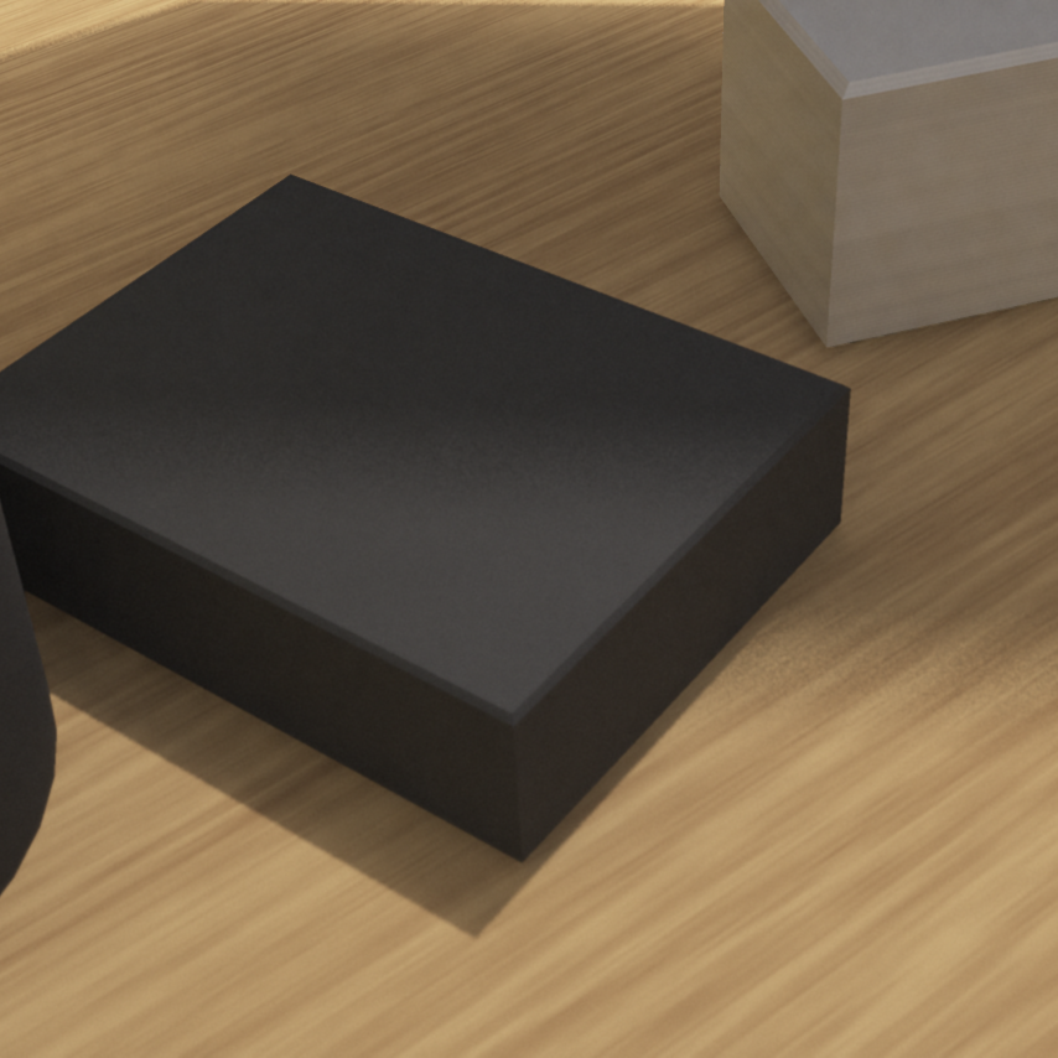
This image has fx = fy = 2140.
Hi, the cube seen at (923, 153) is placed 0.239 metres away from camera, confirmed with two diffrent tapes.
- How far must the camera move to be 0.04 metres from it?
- That comes to 0.199 metres.
